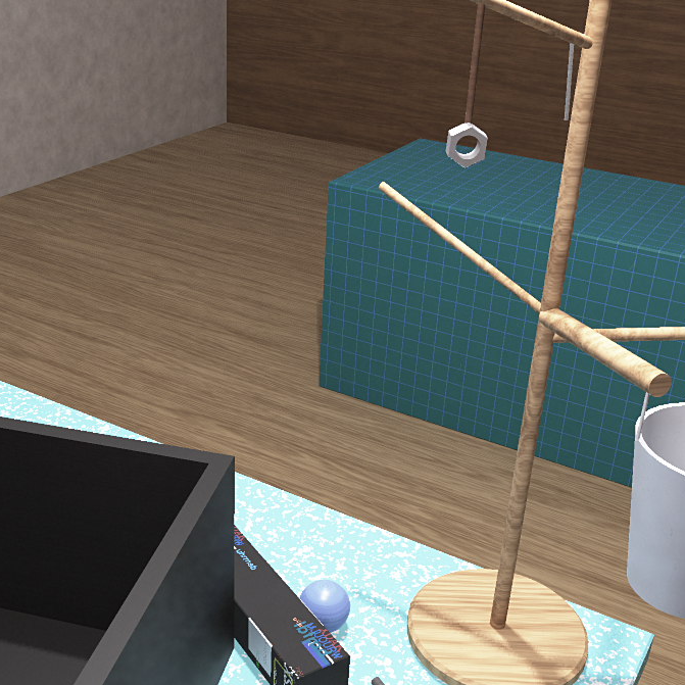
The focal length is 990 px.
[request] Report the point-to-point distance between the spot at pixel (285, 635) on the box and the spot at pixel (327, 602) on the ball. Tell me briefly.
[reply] Just about 49mm.
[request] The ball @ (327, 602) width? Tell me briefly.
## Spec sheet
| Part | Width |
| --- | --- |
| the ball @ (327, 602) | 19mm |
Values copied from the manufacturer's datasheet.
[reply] 19mm, as you mentioned.
